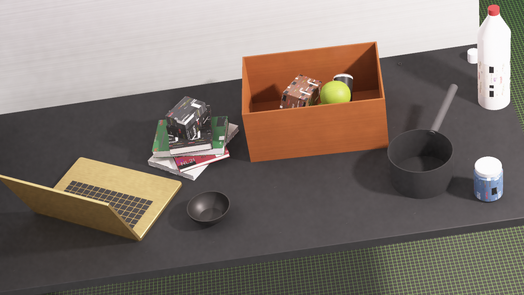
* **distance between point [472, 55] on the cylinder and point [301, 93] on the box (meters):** 0.56
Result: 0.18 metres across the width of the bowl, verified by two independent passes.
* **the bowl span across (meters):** 0.18
